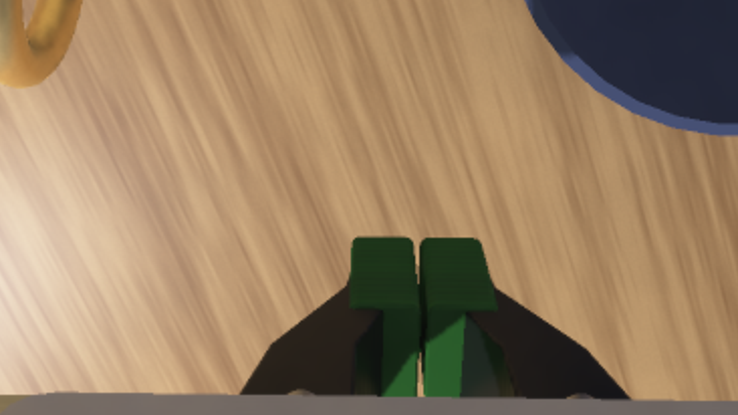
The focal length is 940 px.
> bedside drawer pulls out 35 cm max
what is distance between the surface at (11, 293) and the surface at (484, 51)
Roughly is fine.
15 cm
